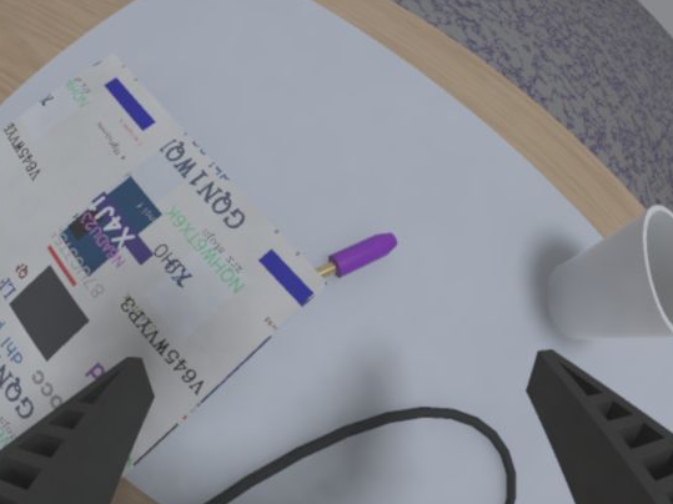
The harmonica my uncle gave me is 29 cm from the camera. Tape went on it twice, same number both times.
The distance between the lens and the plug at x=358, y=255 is 17.7 cm.
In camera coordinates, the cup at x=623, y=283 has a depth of 15.4 cm.
